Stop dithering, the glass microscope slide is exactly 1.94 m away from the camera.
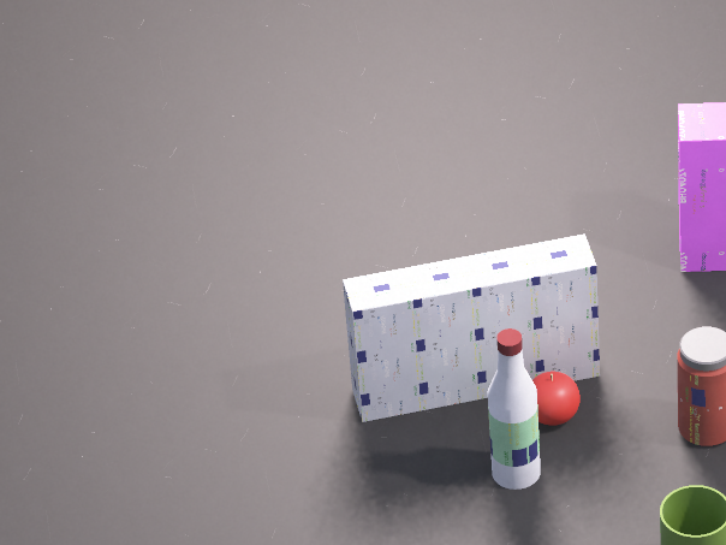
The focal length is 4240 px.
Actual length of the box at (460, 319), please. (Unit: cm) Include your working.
Distance: about 522.7 cm
Endpoints: (349, 351), (597, 304)
Apparent span = sqrt((597 - 349)^2 + (351 - 304)^2) = 252 px
True span = distance * apparent span / focal length = 522.7 * 252 / 4240 = 31.1 cm
